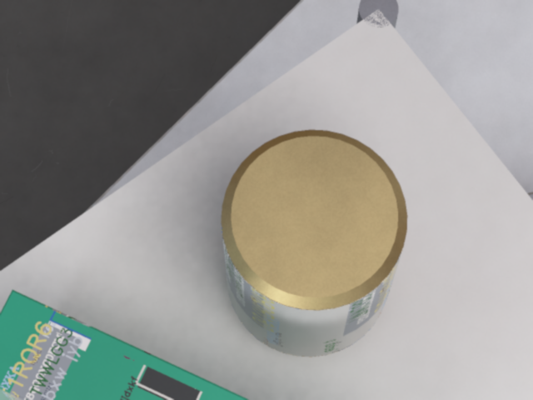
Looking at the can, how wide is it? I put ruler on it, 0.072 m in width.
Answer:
0.072 m
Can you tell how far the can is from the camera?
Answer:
0.674 m
